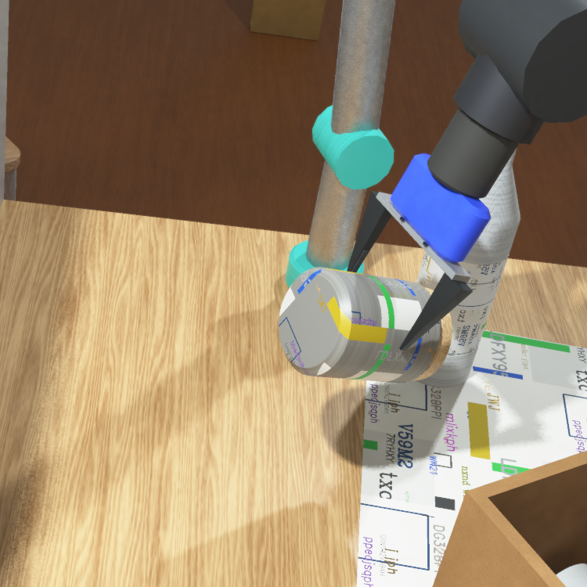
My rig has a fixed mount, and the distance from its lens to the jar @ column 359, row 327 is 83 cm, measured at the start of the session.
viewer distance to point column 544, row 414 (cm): 106.8
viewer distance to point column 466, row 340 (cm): 104.6
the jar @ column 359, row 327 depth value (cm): 83
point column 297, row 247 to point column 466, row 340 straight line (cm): 20
